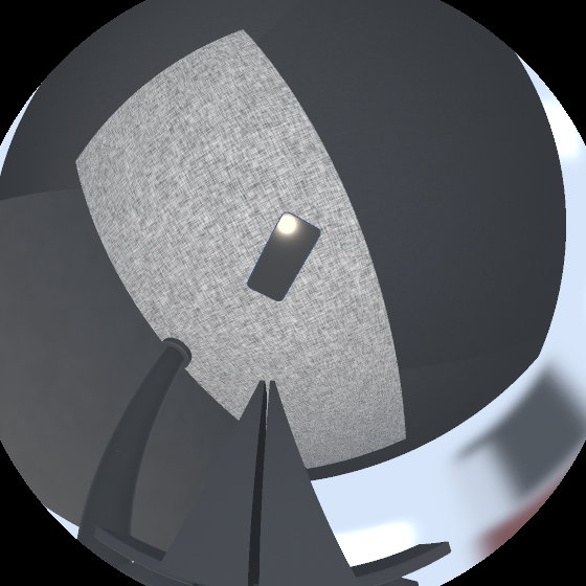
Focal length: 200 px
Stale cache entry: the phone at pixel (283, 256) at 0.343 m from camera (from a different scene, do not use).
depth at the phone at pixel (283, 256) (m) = 0.358
